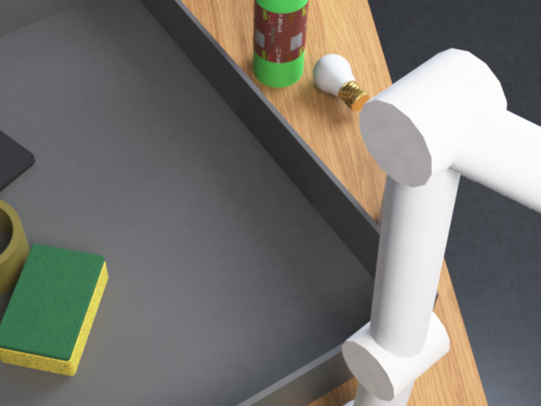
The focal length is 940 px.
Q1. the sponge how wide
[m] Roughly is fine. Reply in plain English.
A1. I'd put it at 0.08 m.

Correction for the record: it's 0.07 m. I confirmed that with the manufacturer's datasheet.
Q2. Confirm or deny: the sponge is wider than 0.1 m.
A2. no

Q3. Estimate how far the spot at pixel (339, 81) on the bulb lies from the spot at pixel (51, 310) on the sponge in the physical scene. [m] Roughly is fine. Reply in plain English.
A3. It comes to 0.36 m.

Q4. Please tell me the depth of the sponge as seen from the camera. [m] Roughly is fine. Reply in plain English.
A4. Depth: 0.77 m.

